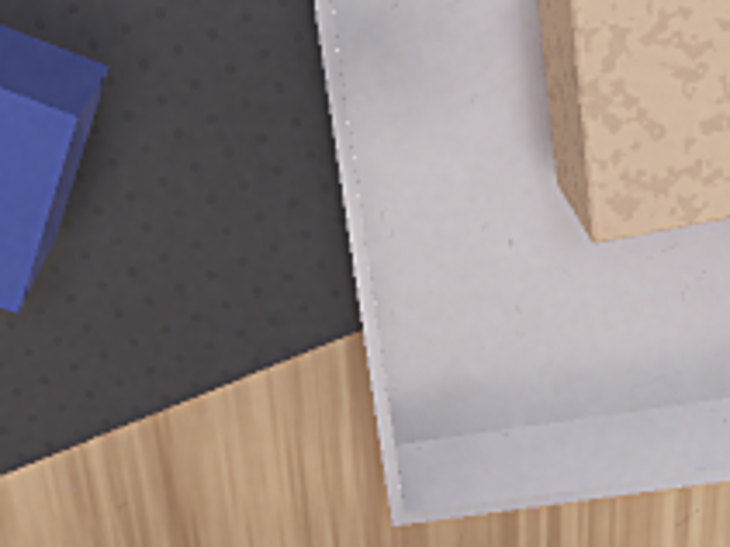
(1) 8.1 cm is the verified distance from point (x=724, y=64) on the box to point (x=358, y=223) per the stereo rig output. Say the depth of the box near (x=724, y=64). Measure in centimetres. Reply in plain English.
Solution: The camera is separated from the box near (x=724, y=64) by 25.2 cm.
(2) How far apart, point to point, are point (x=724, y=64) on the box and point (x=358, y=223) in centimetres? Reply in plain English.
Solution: From point (x=724, y=64) on the box to point (x=358, y=223) it is 8.1 cm.
